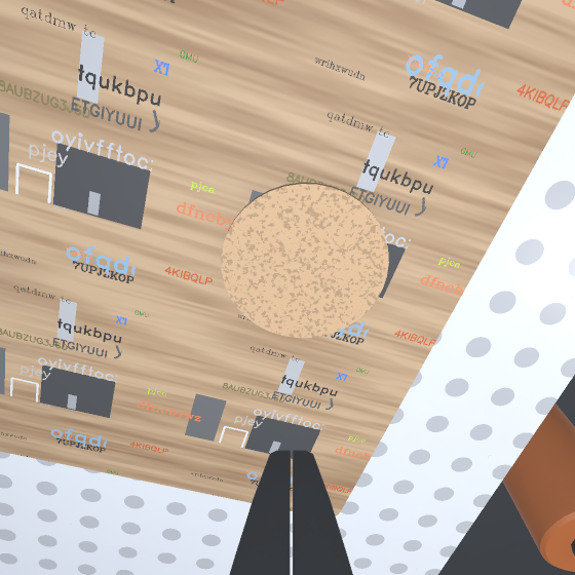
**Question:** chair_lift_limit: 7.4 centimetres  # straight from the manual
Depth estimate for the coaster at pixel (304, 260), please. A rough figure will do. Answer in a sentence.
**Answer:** The distance between the lens and the coaster at pixel (304, 260) is 26 centimetres.

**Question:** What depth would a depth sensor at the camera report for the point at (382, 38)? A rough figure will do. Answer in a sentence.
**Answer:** The distance between the lens and the point at (382, 38) is 21 centimetres.

